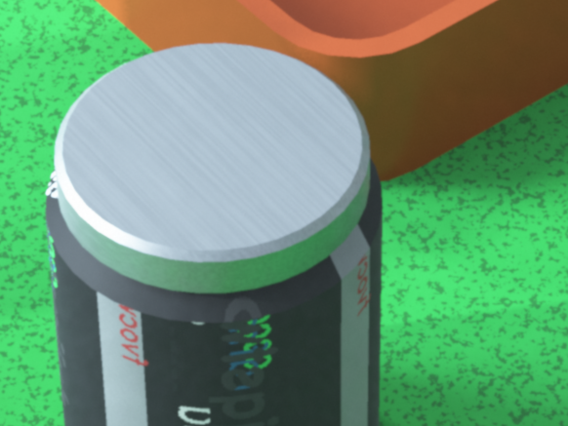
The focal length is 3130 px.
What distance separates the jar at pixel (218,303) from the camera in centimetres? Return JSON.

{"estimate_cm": 77.3}

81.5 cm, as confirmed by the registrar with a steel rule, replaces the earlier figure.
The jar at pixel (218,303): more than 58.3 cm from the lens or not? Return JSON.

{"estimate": true}

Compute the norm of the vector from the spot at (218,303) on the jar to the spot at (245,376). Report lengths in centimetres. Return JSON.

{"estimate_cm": 2.6}

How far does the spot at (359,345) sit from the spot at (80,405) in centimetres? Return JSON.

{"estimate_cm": 8}

